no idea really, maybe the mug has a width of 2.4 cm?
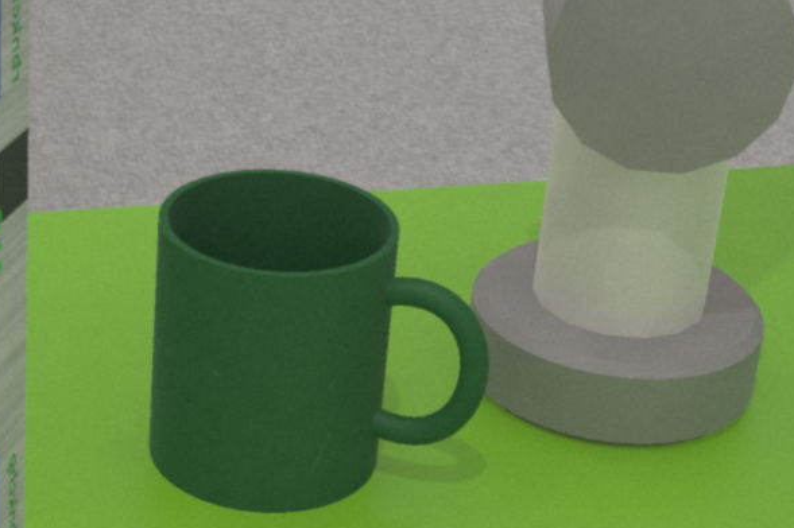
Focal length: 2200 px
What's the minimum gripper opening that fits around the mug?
~11.1 cm

